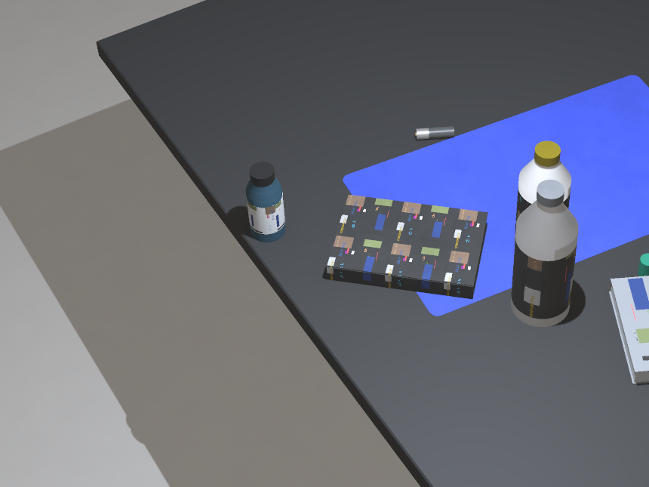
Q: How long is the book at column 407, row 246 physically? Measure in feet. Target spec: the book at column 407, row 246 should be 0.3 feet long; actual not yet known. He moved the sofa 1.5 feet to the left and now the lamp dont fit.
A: 0.6
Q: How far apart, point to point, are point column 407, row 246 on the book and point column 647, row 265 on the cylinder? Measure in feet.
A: 0.9
